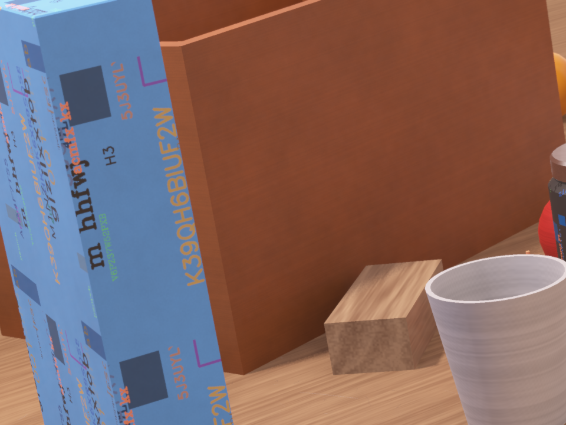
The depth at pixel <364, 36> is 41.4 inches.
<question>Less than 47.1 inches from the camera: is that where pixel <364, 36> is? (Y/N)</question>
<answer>Y.</answer>
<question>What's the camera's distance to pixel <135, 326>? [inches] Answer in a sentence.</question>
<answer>Along the camera's viewing axis, pixel <135, 326> is 28 inches out.</answer>
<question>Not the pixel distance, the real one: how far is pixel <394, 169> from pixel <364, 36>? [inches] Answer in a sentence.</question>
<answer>Between pixel <394, 169> and pixel <364, 36>, the distance is 3.3 inches.</answer>
